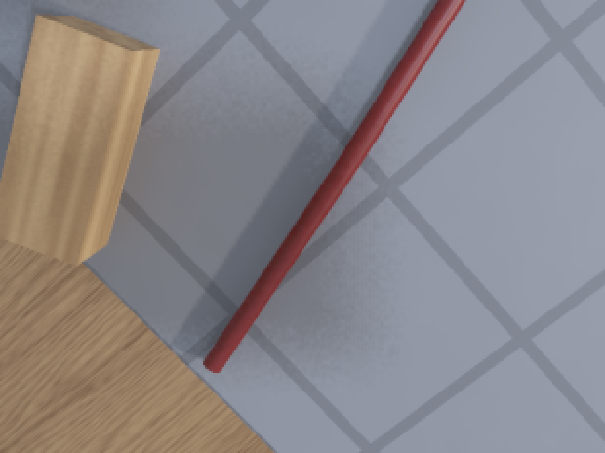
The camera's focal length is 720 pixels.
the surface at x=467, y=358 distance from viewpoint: 171 mm.
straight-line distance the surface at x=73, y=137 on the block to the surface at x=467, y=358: 102 mm.
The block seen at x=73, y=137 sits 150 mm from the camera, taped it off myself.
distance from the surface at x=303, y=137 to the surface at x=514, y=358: 71 mm.
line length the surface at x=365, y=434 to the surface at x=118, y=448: 910 mm.
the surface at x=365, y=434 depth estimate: 176 mm.
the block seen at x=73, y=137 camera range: 150 mm.
